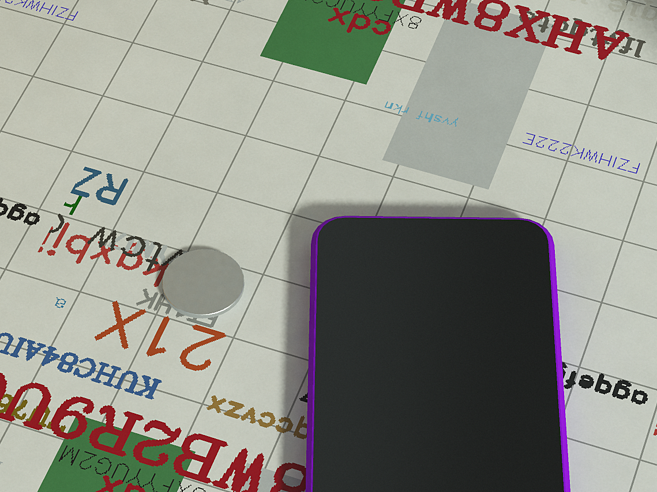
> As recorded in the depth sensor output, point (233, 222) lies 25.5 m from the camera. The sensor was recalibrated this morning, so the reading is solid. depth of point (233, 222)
I think there's been a mix-up: it looks like 25.5 in, not 25.5 m.
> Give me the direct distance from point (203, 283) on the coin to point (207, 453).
2.3 in
